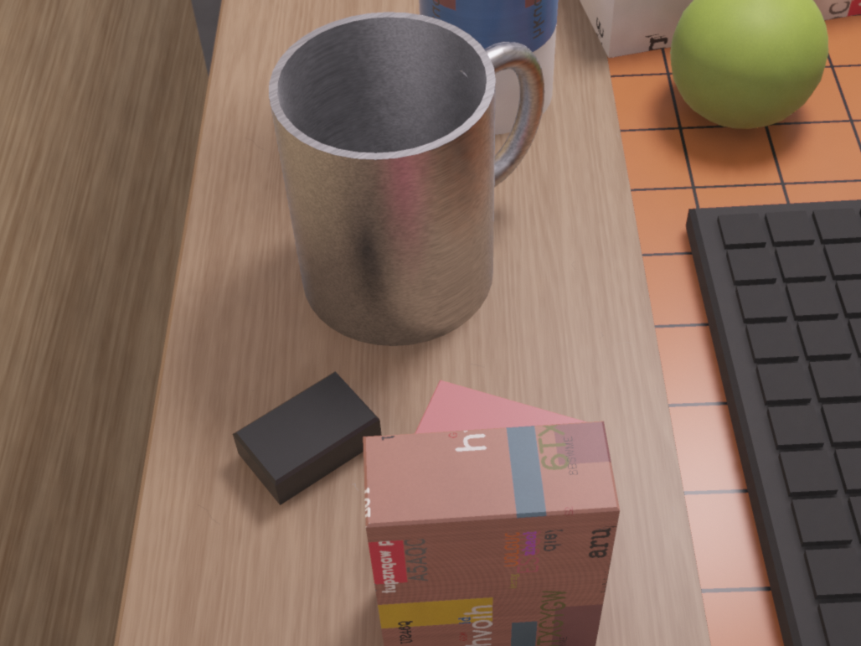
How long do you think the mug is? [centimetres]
12.3 cm.
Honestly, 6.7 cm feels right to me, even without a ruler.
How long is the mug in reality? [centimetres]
12.3 cm.
